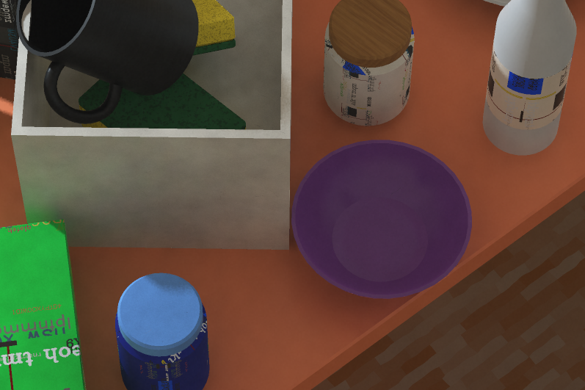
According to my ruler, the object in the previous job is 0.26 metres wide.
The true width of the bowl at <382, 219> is 0.14 metres.
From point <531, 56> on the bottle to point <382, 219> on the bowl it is 0.19 metres.
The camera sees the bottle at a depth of 1.79 metres.
